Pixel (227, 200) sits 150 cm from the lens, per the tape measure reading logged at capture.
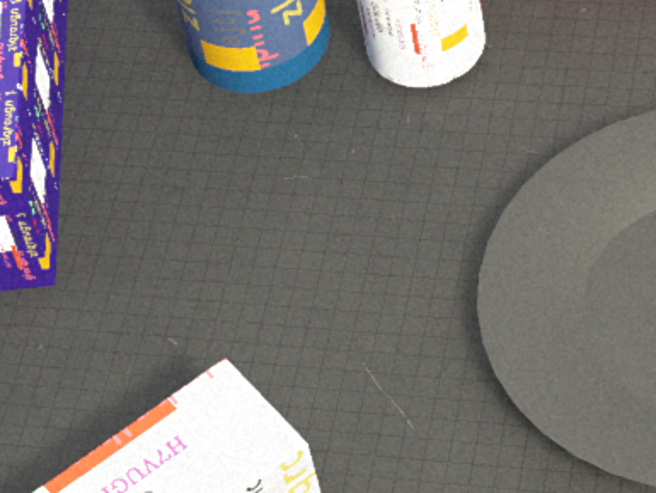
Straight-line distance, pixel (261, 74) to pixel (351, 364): 20.5 cm.
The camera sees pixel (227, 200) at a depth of 150 cm.
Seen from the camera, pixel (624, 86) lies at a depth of 151 cm.
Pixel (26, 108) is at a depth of 145.1 cm.
